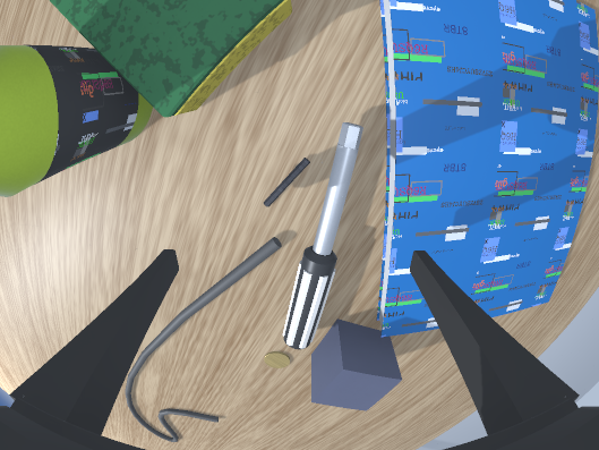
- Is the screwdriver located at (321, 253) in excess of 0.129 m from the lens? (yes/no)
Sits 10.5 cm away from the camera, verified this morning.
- No.
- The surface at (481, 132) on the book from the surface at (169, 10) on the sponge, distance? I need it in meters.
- 0.103 m.
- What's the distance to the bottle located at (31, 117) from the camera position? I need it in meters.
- 0.039 m.
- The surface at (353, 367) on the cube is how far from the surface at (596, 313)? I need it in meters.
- 1.802 m.
